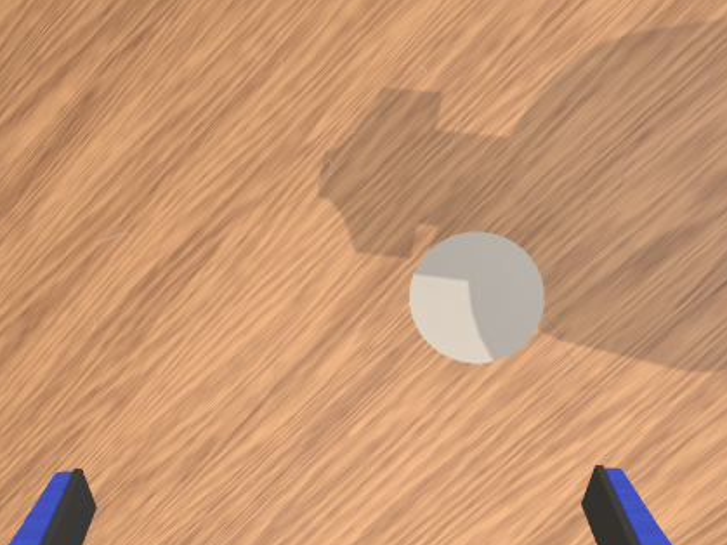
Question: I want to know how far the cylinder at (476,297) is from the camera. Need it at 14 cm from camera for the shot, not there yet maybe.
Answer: About 21.8 cm

